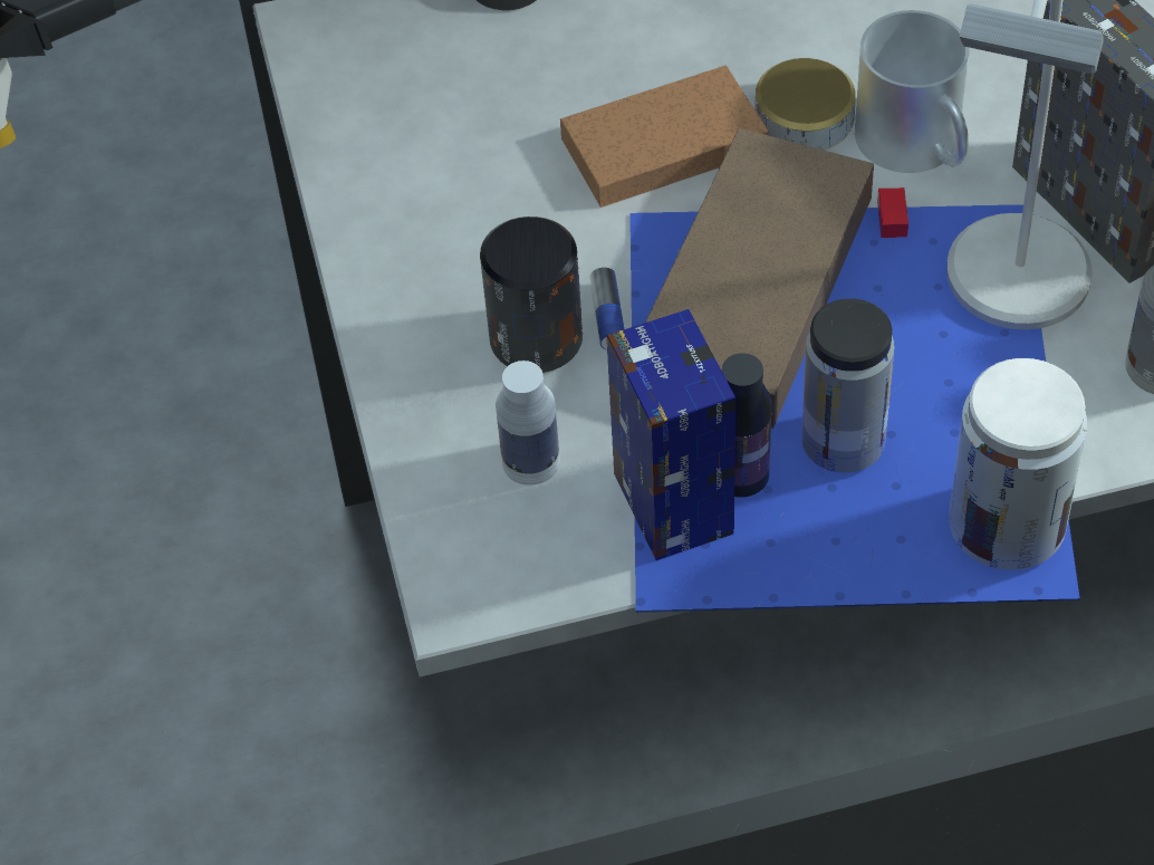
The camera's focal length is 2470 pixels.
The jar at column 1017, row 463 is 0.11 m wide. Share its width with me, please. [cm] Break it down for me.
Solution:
Real size = 11.0 cm (your figure)
There's nothing to calculate: the width is 11.0 cm.
